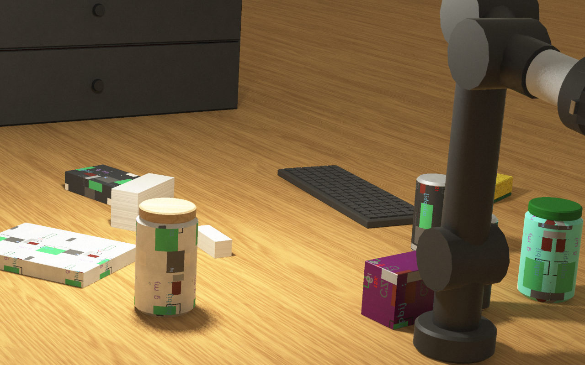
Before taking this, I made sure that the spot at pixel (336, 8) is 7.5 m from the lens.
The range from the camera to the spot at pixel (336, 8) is 7.5 m.
